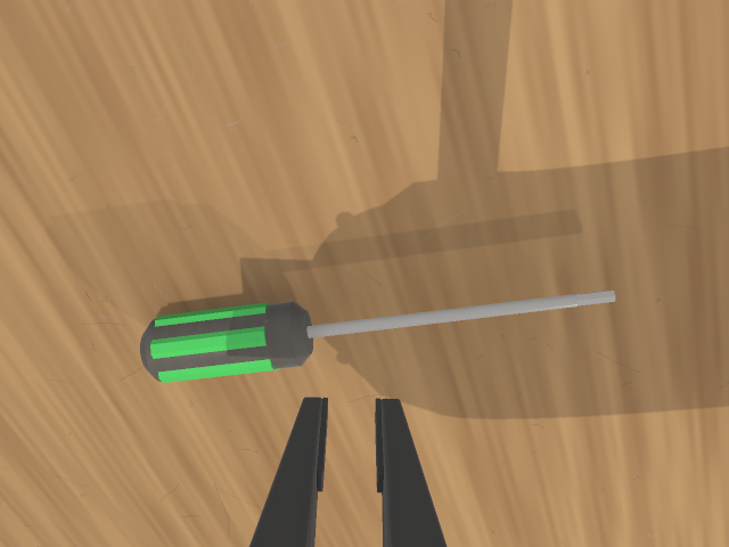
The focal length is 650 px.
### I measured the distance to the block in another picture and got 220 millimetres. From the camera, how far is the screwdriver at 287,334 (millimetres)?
about 175 millimetres

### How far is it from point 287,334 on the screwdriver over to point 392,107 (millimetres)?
about 65 millimetres

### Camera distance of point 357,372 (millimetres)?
about 204 millimetres

